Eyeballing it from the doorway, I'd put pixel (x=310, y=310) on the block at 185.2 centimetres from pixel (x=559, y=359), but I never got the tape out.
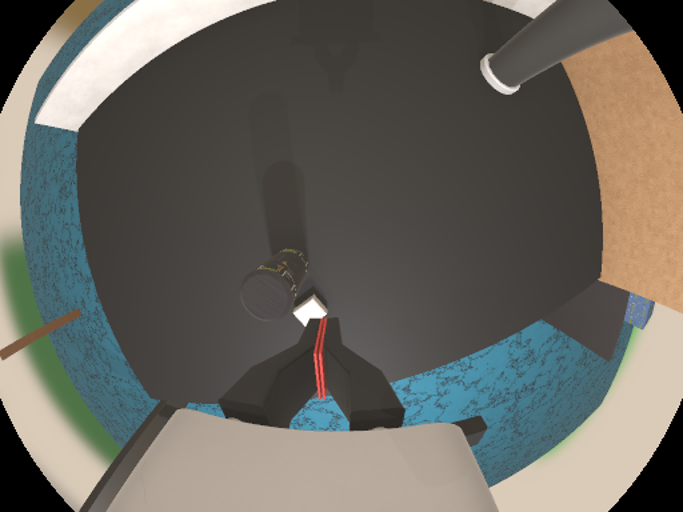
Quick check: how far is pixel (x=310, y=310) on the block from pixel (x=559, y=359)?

238.7 centimetres

